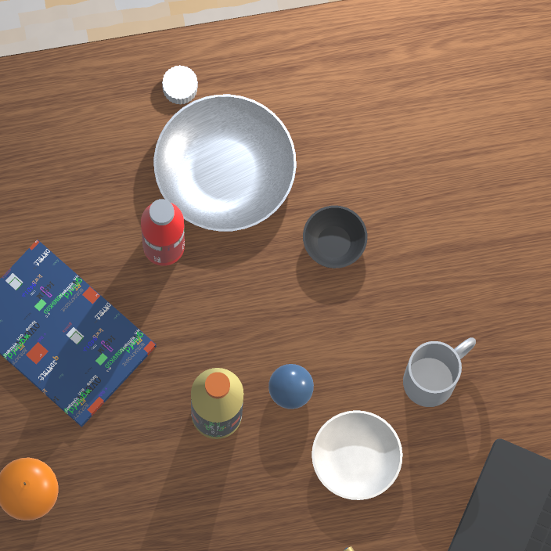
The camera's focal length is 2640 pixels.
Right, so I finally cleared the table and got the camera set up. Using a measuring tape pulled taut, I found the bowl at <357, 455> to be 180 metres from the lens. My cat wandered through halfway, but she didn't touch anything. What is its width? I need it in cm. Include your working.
180 metres can't be right, so I'll go by the picture.
Distance ≈ 331.4 cm
Endpoints: (325, 423), (388, 486)
Apparent size = sqrt((388 - 325)^2 + (486 - 423)^2) = 89 px
Actual size = distance * apparent size / focal length = 331.4 * 89 / 2640 = 11.2 cm
